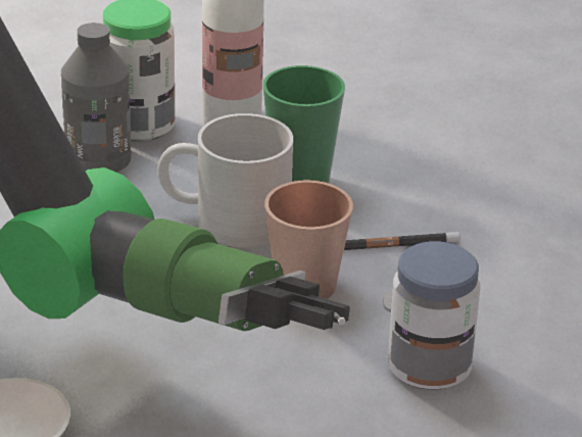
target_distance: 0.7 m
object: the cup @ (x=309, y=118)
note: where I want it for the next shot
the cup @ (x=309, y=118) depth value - 1.5 m
